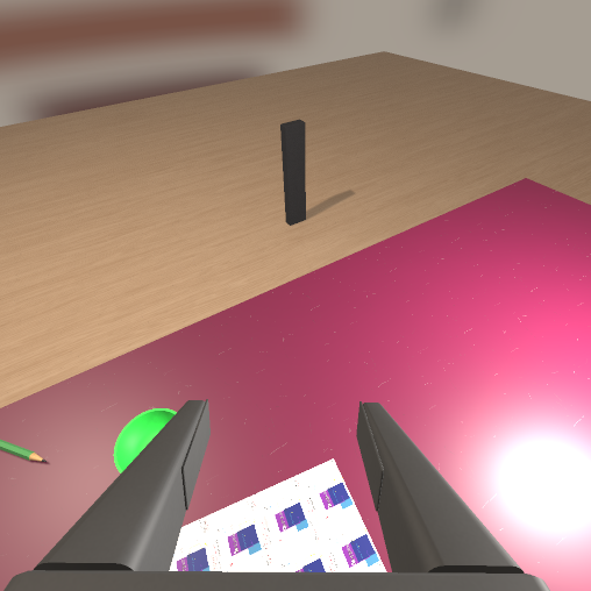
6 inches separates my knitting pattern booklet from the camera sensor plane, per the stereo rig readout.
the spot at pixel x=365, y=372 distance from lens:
19 inches
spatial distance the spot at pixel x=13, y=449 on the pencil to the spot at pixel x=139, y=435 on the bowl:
6 inches
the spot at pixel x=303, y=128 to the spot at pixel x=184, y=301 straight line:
41 inches
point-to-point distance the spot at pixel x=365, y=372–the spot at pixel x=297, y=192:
64 inches
